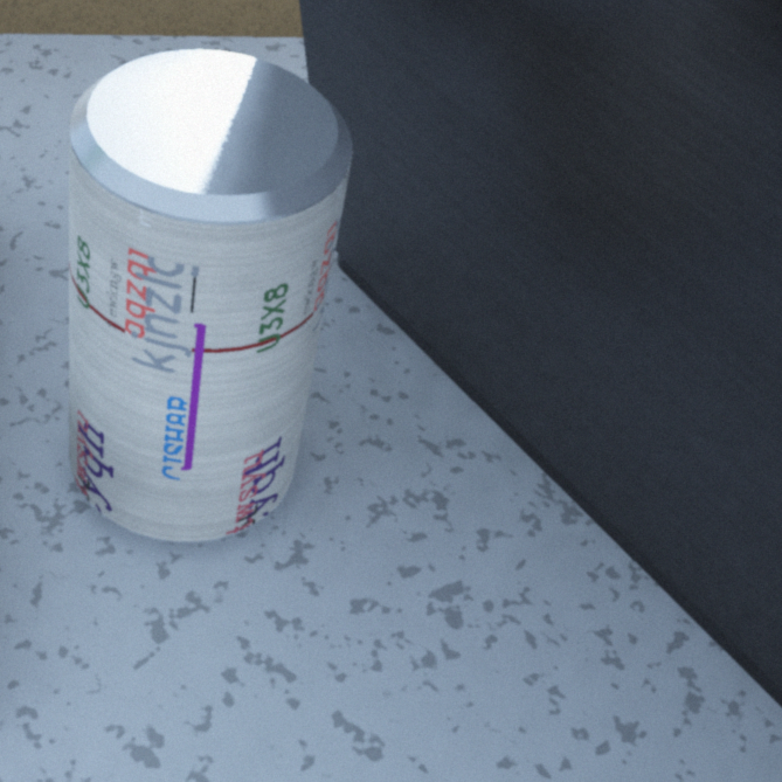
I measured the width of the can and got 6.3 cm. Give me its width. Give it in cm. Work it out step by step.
True size = 6.3 cm (given)
Answer: 6.3 cm
